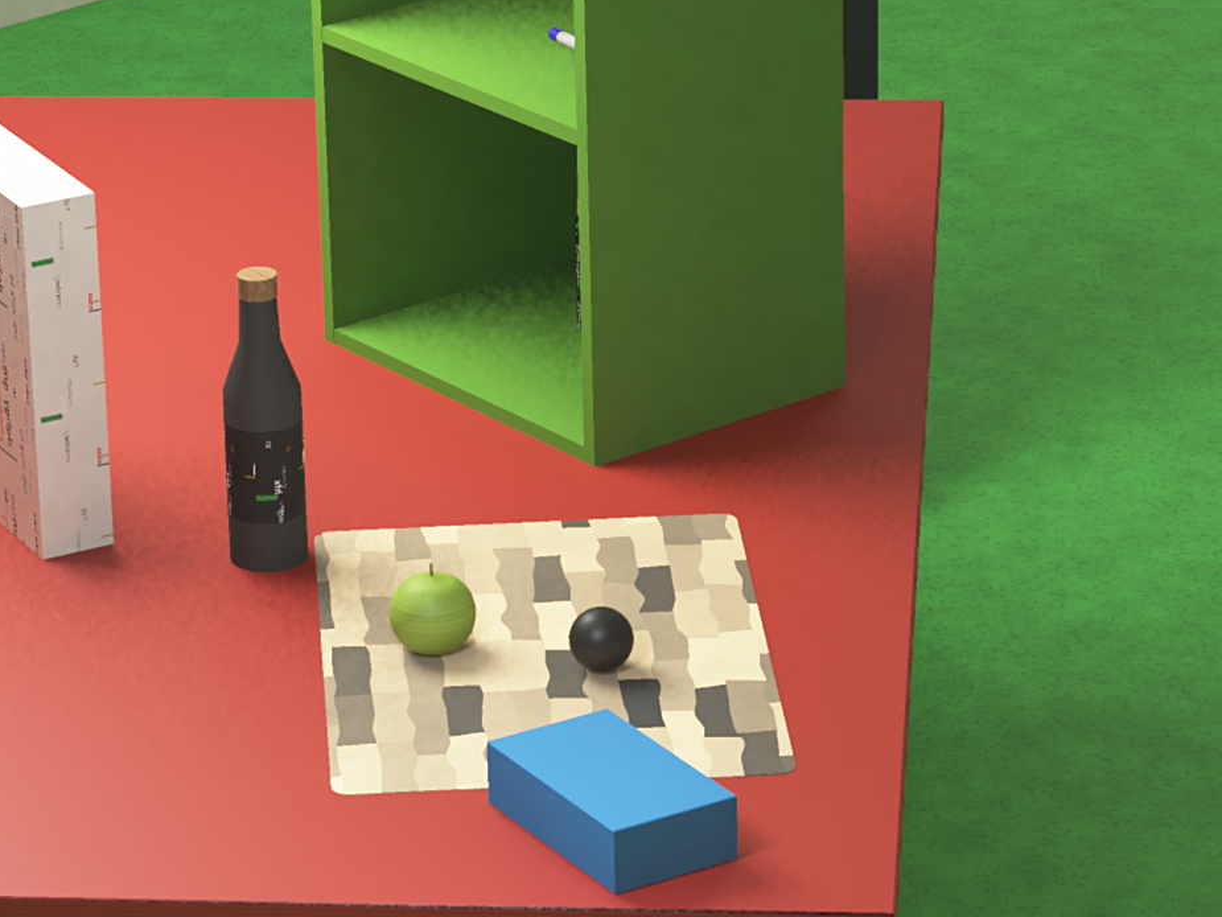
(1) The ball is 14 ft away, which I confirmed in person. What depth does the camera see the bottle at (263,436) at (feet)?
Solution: ~14.6 ft
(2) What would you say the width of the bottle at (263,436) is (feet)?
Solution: ~0.2 ft
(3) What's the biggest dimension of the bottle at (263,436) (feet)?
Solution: ~0.8 ft
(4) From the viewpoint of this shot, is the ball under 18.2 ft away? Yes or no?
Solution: Yes
